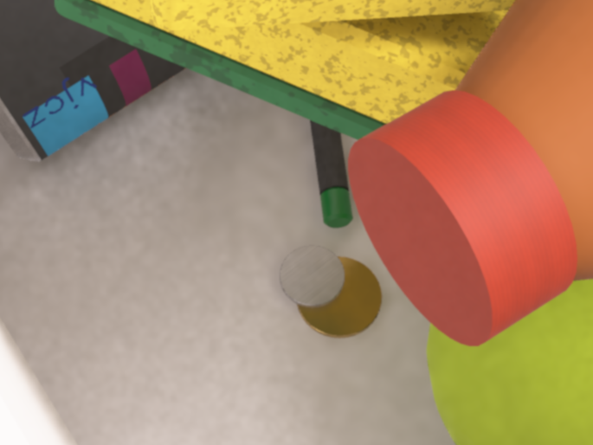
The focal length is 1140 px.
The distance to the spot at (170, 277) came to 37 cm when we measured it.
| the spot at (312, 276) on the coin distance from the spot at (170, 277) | 5 cm |
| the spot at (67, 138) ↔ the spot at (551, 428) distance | 17 cm |
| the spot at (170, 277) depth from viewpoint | 37 cm |
